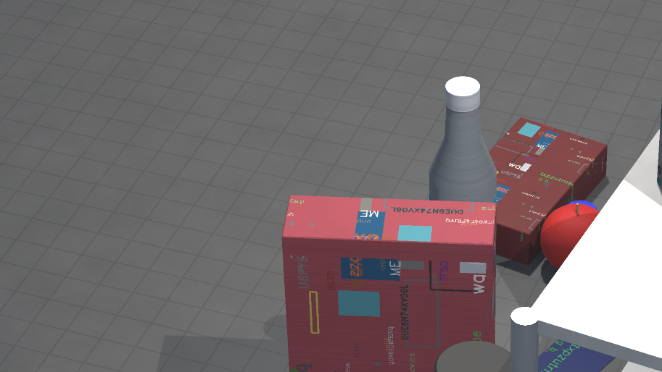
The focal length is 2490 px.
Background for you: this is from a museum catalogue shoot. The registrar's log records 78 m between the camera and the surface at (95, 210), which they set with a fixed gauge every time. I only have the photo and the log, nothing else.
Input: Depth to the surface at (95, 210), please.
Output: That 78 m doesn't fit this picture. I'd estimate 2.42 m.
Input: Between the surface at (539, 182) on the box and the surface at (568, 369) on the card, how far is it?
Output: About 0.23 m.
